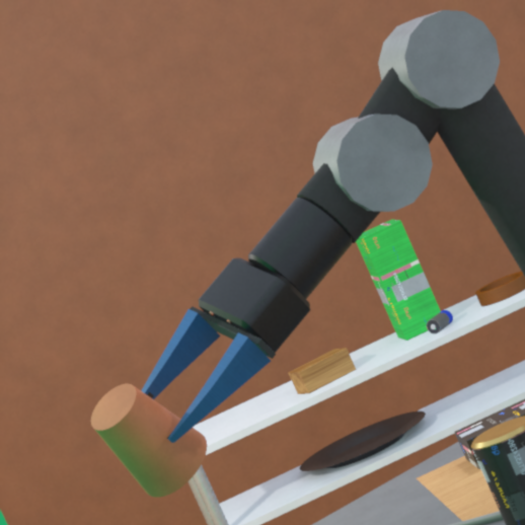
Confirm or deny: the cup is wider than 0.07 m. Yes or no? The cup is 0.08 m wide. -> yes
